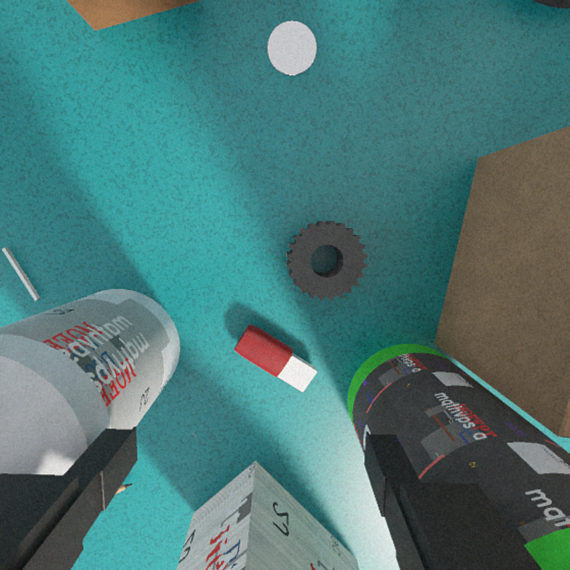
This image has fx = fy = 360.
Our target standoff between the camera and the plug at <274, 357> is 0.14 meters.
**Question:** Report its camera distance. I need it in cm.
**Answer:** ~19.3 centimeters

